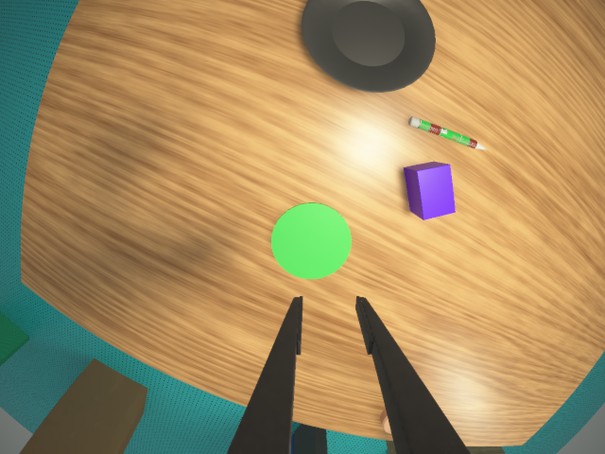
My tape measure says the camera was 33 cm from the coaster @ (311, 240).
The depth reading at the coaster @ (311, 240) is 33 cm.
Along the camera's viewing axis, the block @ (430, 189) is 27.5 cm out.
